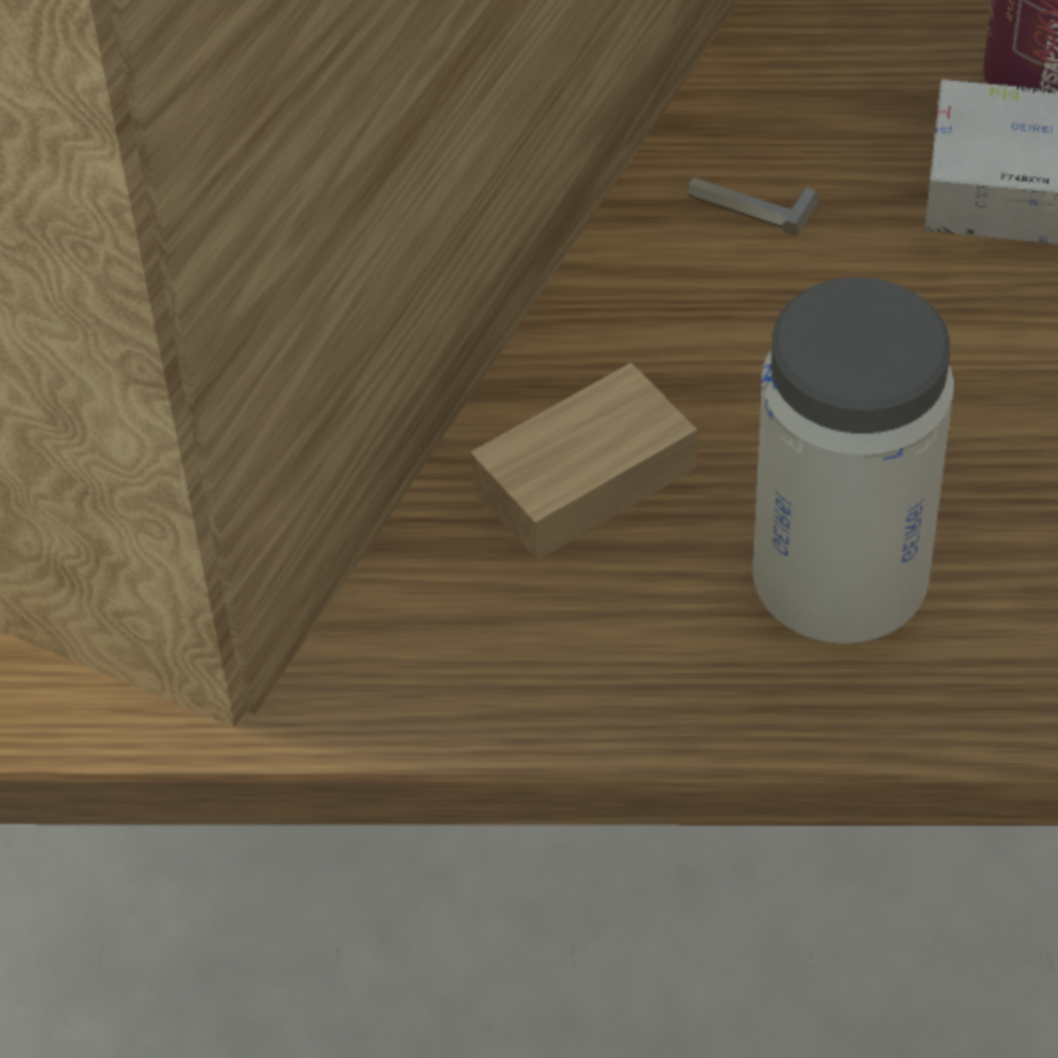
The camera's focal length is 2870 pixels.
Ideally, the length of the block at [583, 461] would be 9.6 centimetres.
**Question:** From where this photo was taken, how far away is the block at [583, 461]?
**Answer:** The camera is 98.8 centimetres from the block at [583, 461].

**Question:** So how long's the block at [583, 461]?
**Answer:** My estimate is 7.4 centimetres.

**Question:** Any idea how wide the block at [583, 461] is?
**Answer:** 4.4 centimetres wide.

